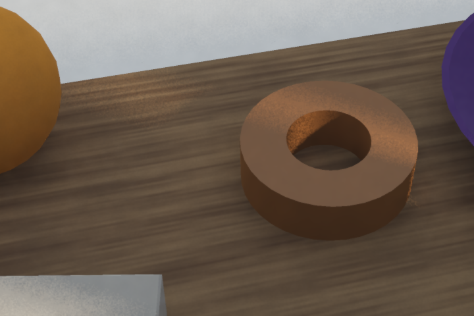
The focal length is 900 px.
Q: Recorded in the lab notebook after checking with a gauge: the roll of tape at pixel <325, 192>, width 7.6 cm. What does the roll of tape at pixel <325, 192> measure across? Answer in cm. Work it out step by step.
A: Physical span ≈ 7.6 cm (given)
There's nothing to calculate: the width is 7.6 cm.
